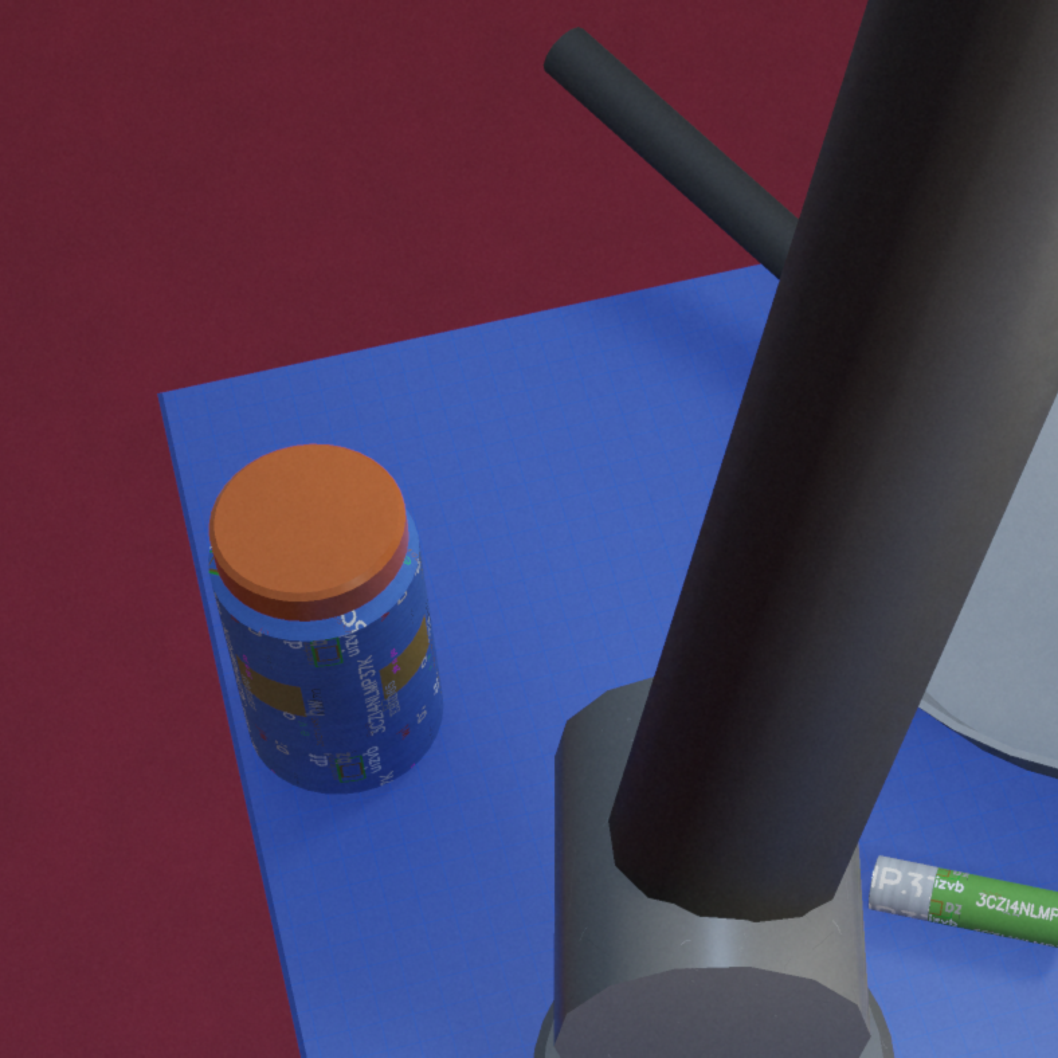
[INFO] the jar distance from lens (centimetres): 98.6
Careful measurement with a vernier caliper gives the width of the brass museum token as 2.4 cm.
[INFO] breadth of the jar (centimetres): 6.6
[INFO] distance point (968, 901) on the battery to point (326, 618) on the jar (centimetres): 23.1
